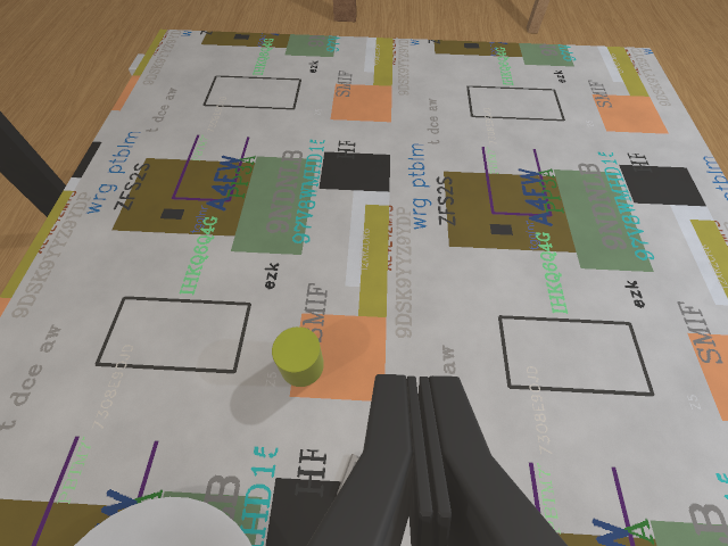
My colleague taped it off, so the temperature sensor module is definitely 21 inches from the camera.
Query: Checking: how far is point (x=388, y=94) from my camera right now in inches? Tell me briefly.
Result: That's 22.6 inches.
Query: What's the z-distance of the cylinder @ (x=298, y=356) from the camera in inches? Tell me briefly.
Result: About 12.7 inches.
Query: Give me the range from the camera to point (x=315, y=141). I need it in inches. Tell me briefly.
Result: Approximately 20.5 inches.
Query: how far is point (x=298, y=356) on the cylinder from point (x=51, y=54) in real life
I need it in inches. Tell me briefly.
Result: Roughly 106.7 inches.
